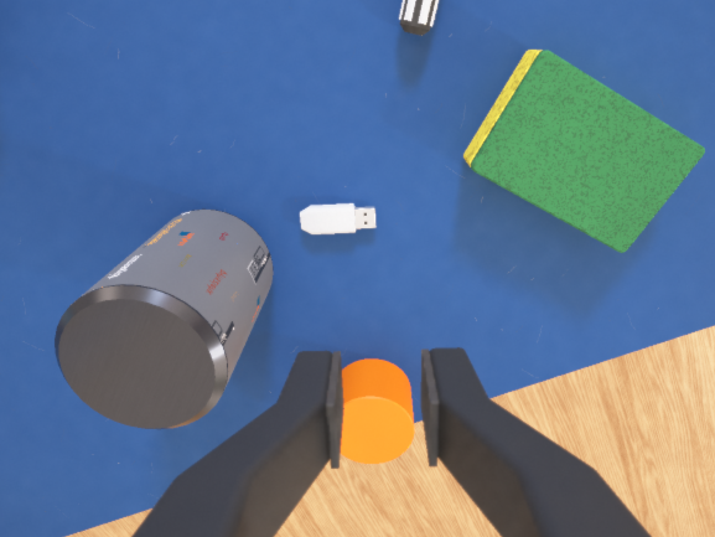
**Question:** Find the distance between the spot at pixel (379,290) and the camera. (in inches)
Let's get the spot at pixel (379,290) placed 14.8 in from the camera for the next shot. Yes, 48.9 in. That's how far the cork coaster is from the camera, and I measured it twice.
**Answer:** about 12.6 in

